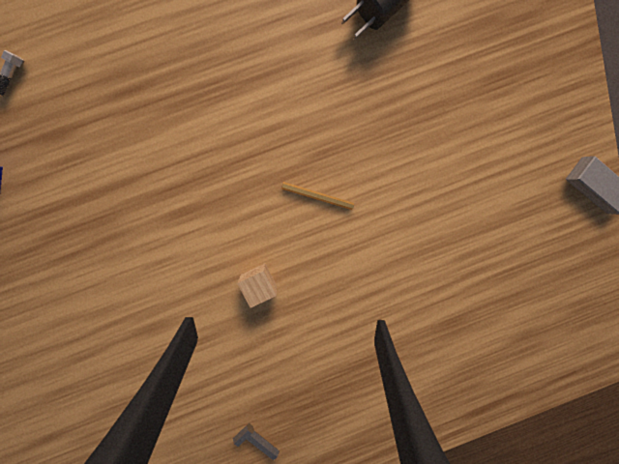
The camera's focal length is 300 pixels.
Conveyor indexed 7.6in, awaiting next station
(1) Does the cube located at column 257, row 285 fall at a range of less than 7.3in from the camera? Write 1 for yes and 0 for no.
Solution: 0
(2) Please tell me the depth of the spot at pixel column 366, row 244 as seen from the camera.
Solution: 9.7in.
